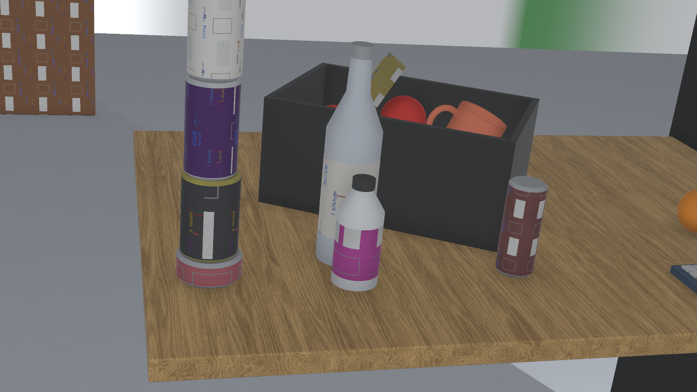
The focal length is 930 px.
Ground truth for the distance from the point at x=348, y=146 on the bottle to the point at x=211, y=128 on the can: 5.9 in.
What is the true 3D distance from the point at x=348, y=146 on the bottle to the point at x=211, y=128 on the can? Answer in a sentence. I'll go with the given 5.9 in.
